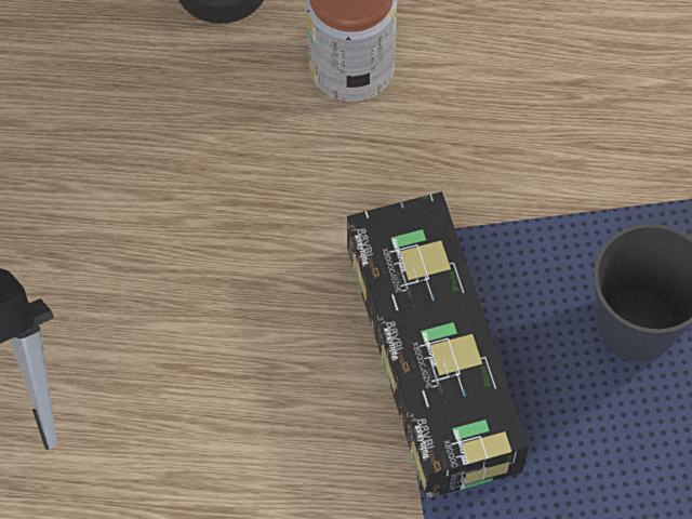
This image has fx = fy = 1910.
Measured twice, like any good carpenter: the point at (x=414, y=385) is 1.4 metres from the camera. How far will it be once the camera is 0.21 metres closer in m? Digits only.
1.19
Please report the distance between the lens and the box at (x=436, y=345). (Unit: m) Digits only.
1.41
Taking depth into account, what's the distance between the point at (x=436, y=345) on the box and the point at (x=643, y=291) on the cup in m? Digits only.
0.19
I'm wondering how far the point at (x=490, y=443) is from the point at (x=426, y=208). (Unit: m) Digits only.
0.19
